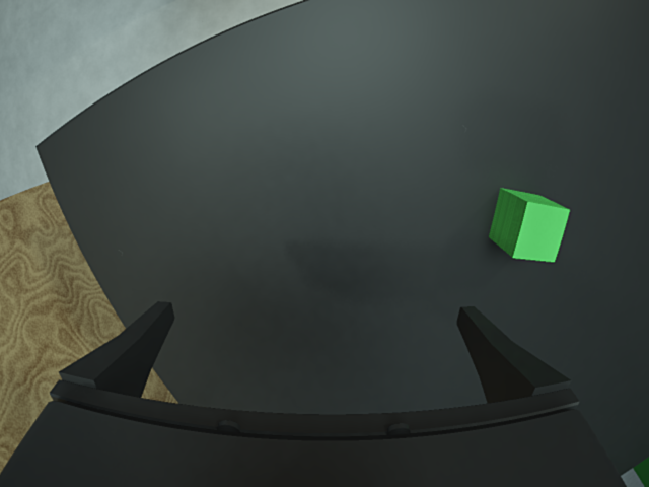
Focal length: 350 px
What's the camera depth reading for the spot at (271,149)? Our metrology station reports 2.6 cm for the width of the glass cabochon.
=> ~19.6 cm
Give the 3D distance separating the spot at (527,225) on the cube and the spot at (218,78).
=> ~19.8 cm
